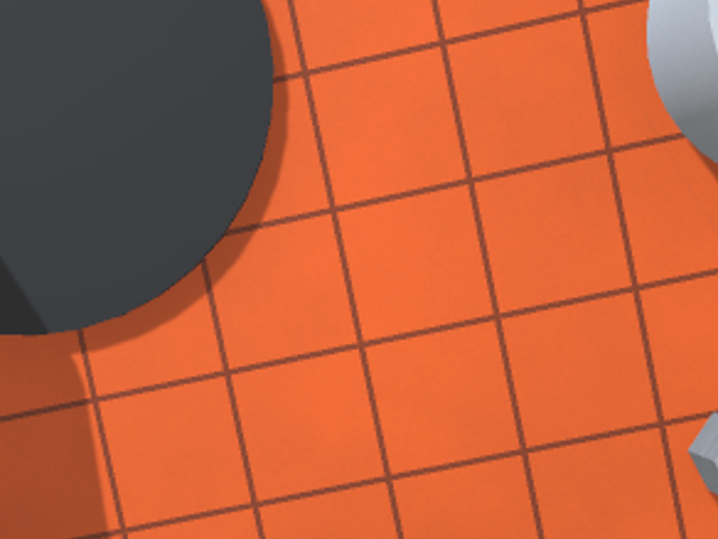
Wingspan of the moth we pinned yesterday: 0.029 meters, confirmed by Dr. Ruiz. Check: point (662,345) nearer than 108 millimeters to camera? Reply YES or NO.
NO
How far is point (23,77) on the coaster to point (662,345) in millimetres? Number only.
141
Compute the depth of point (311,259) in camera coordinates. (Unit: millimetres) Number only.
143
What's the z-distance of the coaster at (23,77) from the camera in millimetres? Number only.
131
